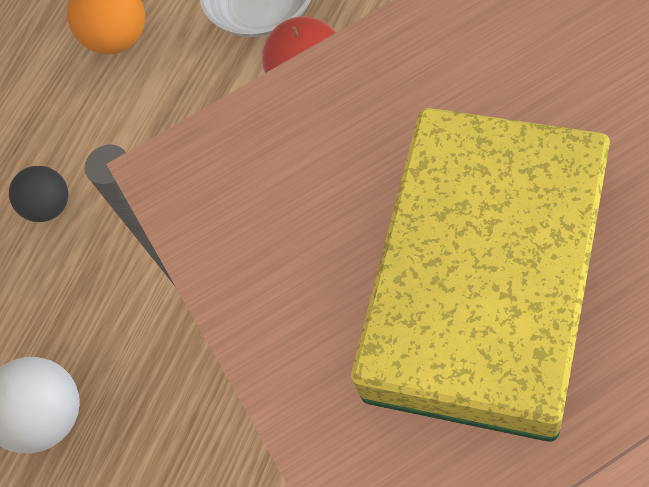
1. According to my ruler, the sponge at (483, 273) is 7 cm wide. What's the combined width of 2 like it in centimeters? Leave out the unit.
14
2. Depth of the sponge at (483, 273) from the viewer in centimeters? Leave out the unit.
34
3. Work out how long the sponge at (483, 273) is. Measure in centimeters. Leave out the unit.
11
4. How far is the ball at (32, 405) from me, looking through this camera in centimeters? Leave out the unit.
64
